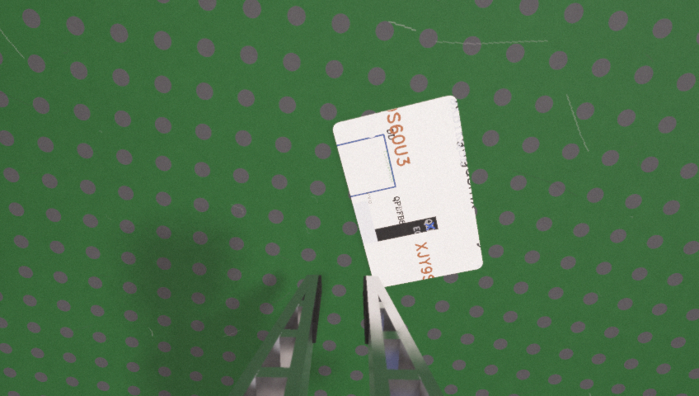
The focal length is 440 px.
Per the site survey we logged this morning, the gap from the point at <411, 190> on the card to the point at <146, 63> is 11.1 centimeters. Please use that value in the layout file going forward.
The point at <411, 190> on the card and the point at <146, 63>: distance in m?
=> 0.111
